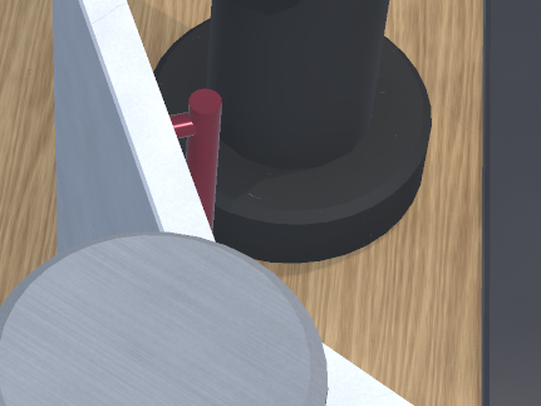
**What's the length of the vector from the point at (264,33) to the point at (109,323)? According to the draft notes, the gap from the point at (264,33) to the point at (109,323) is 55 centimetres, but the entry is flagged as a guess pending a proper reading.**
41.8 centimetres

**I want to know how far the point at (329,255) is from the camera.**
96.9 centimetres

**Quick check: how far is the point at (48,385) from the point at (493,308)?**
49 centimetres

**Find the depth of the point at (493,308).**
95.1 centimetres

